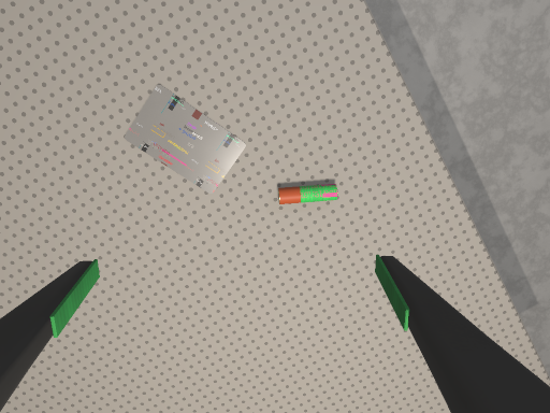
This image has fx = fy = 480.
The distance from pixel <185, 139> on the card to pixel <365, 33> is 16.8 cm.
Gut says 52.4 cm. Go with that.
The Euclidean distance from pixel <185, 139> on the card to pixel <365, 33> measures 16.8 cm.
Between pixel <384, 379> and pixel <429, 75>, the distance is 73.5 cm.
